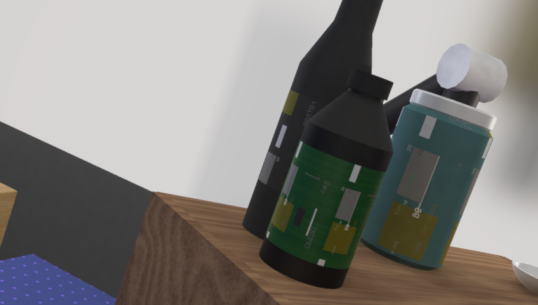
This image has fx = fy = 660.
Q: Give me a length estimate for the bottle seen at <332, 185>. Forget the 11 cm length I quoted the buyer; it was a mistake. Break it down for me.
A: Distance from the camera ≈ 43.8 cm
Edges: (296, 280), (373, 75)
Size in the image = √((373 - 296)² + (280 - 75)²) = 219 px
True size = distance from the camera · size in the image / focal length = 43.8 · 219 / 660 = 14.5 cm
